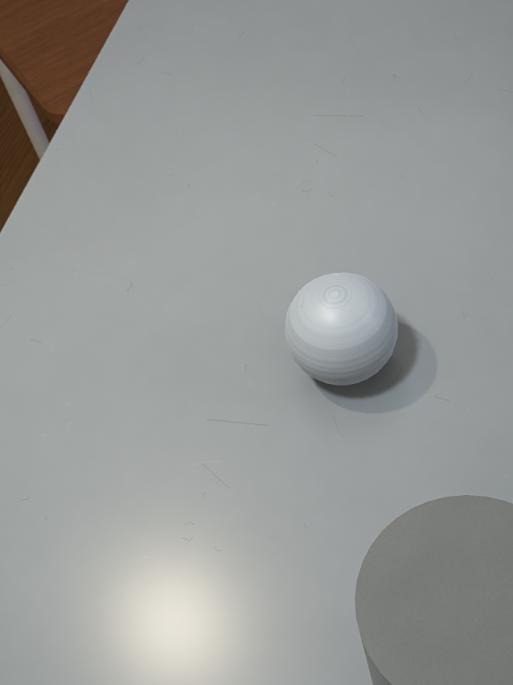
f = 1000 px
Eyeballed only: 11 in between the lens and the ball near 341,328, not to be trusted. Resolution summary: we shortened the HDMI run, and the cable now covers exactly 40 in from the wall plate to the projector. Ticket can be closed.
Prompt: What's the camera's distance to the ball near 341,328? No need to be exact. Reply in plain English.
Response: The ball near 341,328 sits 14 in from the camera.

